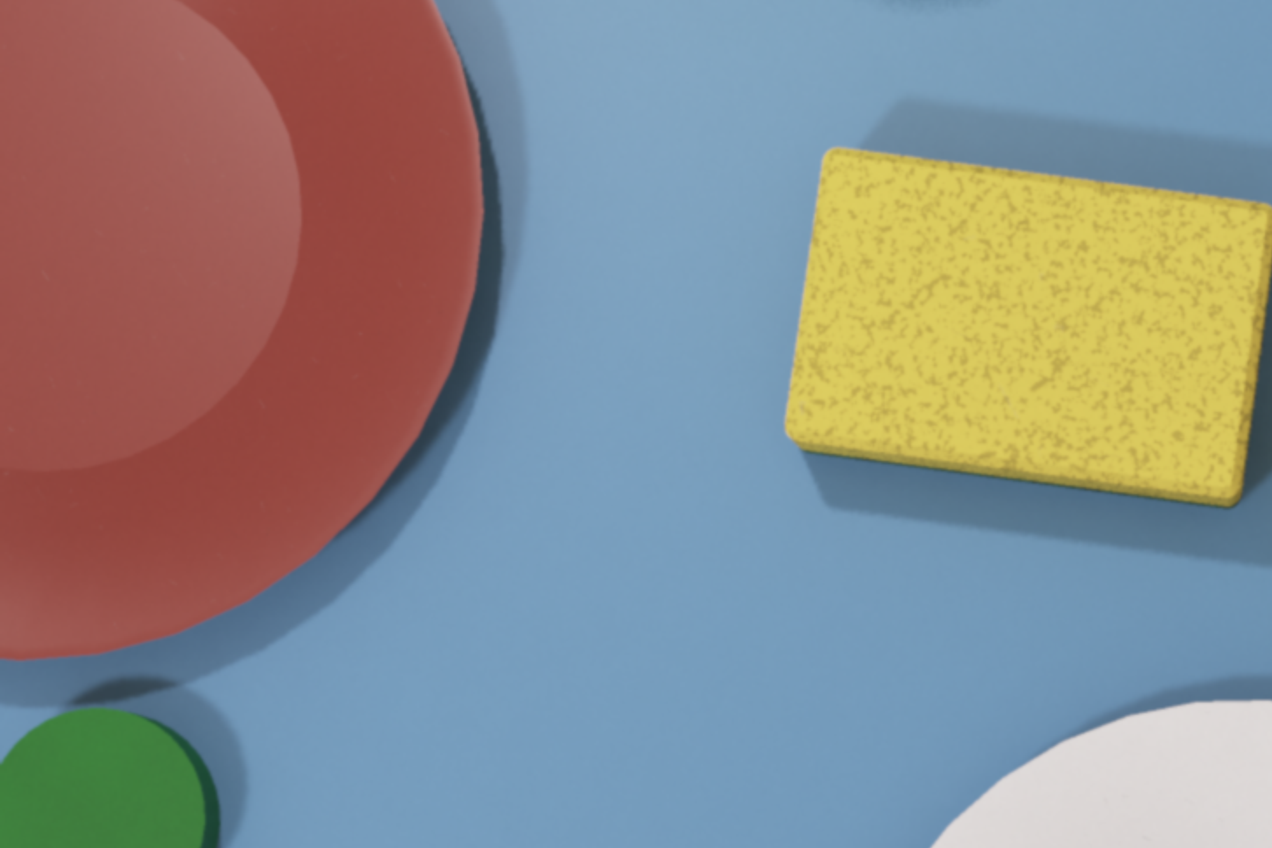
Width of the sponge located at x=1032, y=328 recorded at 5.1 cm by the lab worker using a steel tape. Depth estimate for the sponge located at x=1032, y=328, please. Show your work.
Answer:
True span ≈ 5.1 cm (your figure)
Endpoints: (1011, 478), (1051, 176)
Span in the image = √((1051 − 1011)² + (478 − 176)²) = 305 px
Focal length ≈ 5510 px
Depth = focal length × true span / span in the image = 5510 × 5.1 / 305 = 92.1 cm
